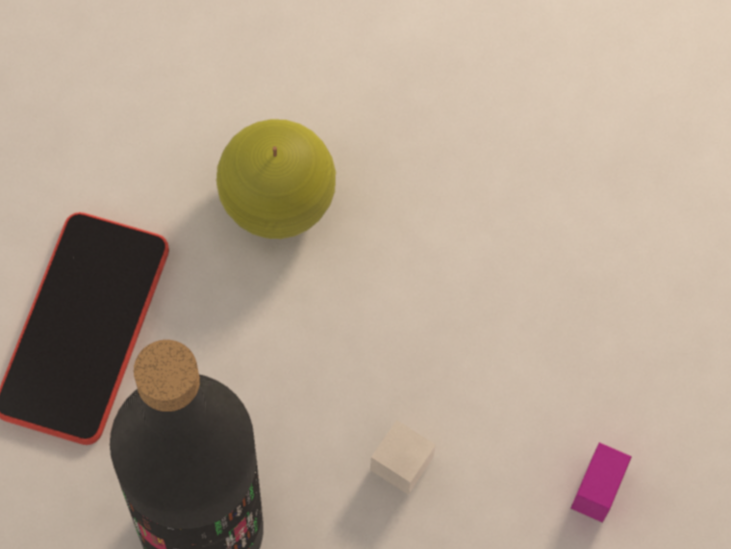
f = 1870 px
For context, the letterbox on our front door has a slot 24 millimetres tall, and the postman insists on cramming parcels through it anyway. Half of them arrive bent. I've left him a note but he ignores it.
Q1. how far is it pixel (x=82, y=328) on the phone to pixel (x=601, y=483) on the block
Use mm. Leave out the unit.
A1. 341

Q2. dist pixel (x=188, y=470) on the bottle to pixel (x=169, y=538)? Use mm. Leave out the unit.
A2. 95

